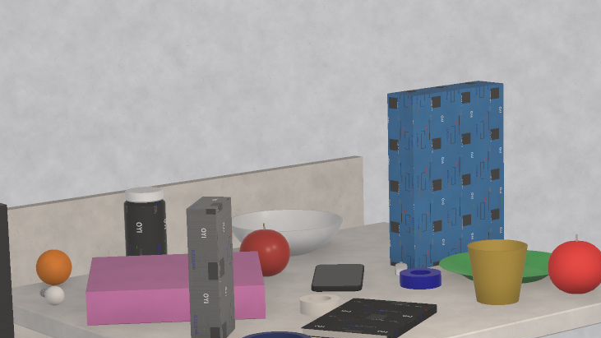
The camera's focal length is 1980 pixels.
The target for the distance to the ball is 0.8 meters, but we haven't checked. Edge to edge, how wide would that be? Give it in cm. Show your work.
Depth ≈ 298.6 cm
Opposite edges: (36, 267), (71, 267)
Size in pixels = 71 - 36 = 35 px
Physical size = depth · size in pixels / focal length = 298.6 · 35 / 1980 = 5.3 cm
